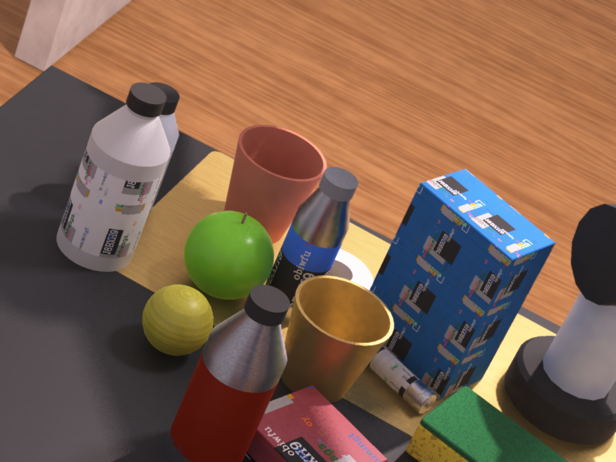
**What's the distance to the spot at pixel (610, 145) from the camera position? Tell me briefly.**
Approximately 3.4 metres.

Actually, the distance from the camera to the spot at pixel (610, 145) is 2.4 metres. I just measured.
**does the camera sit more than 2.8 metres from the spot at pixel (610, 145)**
No

